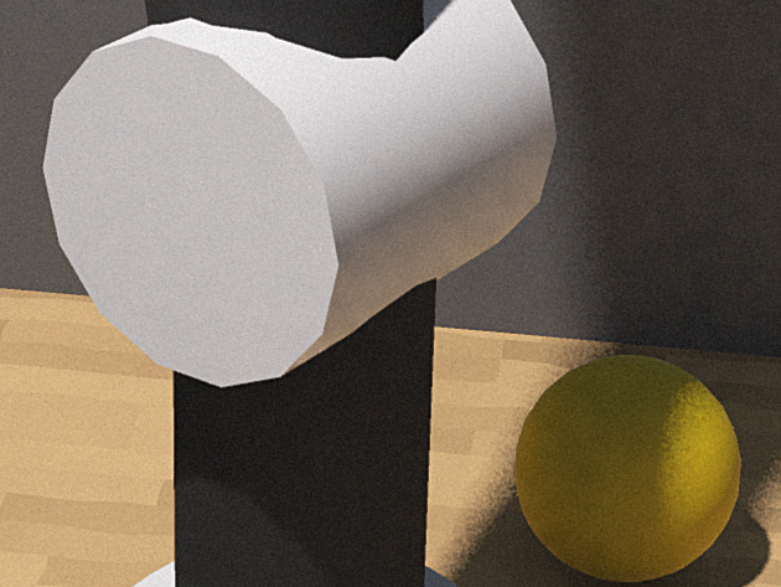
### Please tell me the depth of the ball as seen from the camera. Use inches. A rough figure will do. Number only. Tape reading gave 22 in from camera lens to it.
22

